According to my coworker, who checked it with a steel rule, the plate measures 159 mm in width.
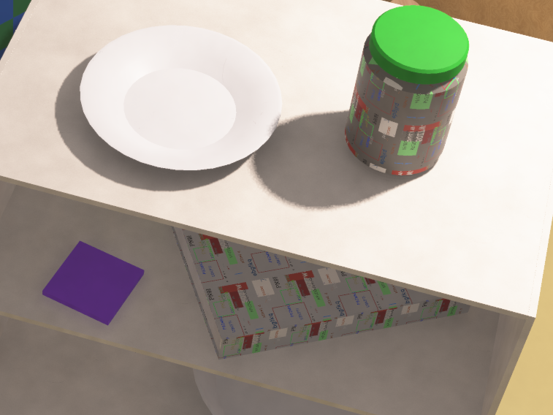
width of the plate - 159 mm.
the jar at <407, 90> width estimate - 77 mm.
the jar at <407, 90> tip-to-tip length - 132 mm.
